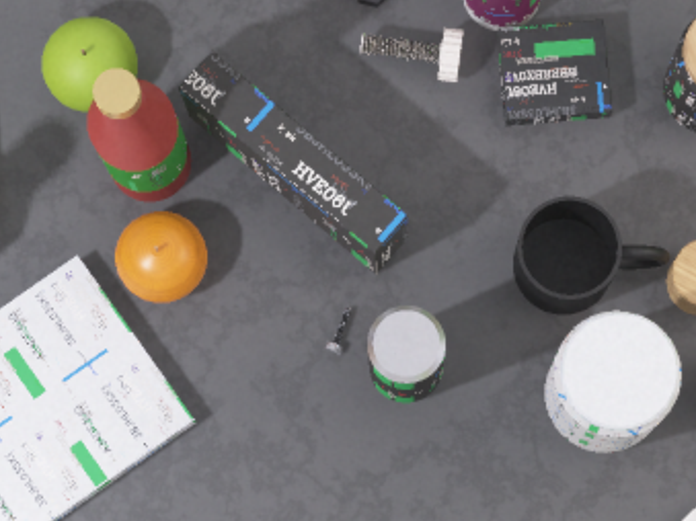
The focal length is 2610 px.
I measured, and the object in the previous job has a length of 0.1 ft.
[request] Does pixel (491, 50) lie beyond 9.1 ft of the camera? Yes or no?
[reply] no
